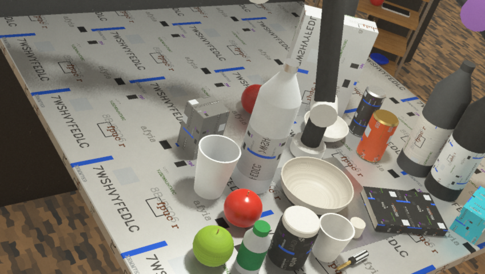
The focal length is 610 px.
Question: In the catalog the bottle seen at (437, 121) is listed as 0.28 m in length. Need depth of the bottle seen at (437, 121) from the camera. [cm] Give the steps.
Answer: Actual span ≈ 28.0 cm, as given
Edges: (406, 172), (471, 62)
Apparent span = √((471 - 406)² + (172 - 62)²) = 128 px
Distance = focal length · actual span / apparent span = 610 · 28.0 / 128 = 133.4 cm
